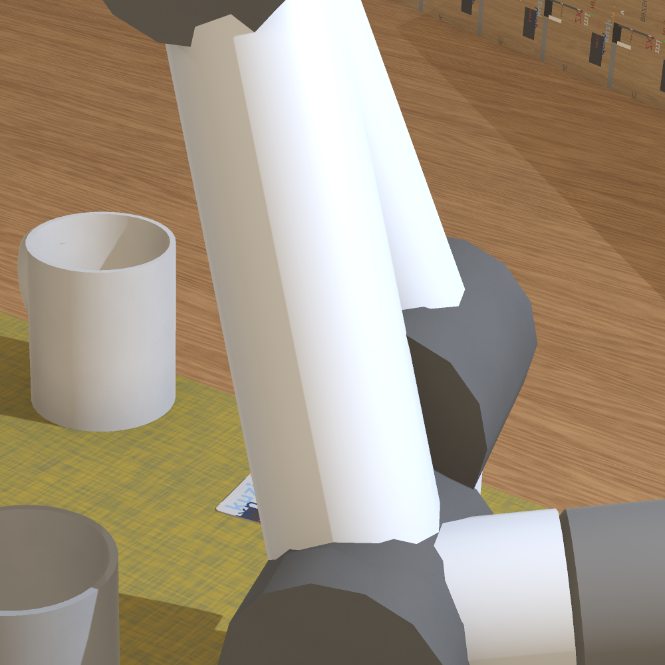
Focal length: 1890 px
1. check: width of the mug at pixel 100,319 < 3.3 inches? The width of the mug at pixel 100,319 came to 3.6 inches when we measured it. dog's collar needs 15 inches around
nope
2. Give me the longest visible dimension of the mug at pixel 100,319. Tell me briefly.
Along its longest axis, the mug at pixel 100,319 measures 5.7 inches.
